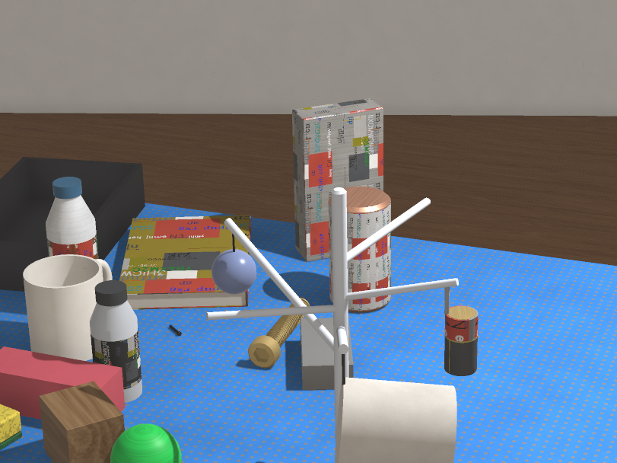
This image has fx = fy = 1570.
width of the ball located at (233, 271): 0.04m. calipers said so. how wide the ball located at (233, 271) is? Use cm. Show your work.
True span = 4.0 cm (given)
There's nothing to calculate: the width is 4.0 cm.
